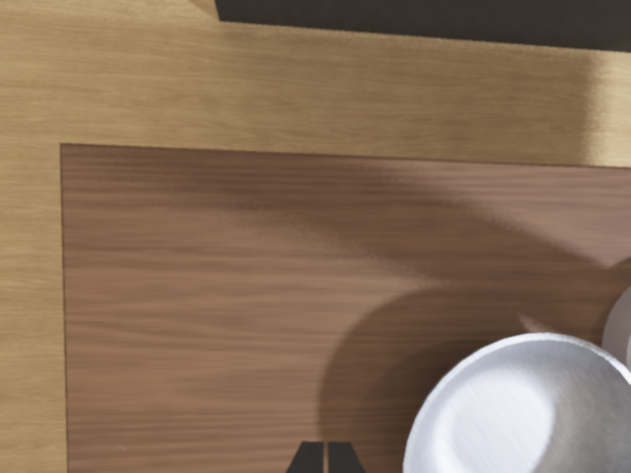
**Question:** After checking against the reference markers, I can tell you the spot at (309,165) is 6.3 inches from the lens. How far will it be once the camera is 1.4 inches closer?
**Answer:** 4.9 inches

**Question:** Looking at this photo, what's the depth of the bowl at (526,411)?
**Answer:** ~7 inches

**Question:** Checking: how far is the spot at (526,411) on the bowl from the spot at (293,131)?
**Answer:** ~23.5 inches

